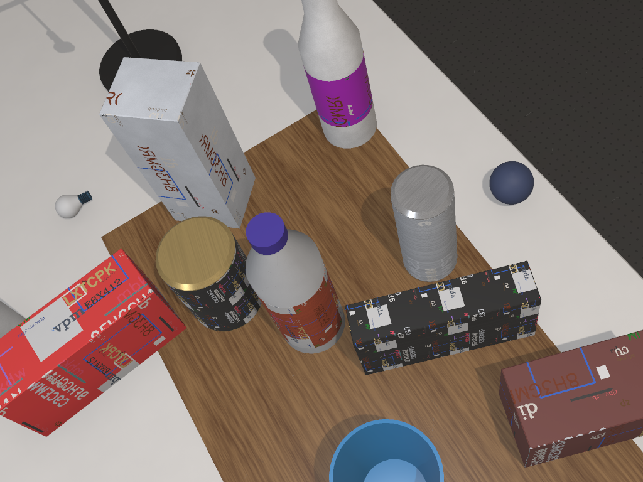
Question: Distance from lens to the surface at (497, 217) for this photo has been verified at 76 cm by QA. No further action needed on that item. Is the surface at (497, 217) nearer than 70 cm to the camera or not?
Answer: no

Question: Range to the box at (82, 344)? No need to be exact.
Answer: 67 cm

